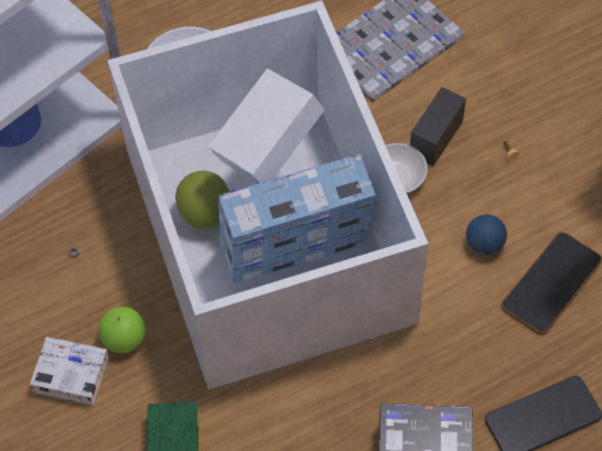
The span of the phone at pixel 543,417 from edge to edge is 0.07 meters.
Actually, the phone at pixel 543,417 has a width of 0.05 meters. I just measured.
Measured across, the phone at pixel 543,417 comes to 0.05 meters.
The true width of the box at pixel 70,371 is 0.06 meters.
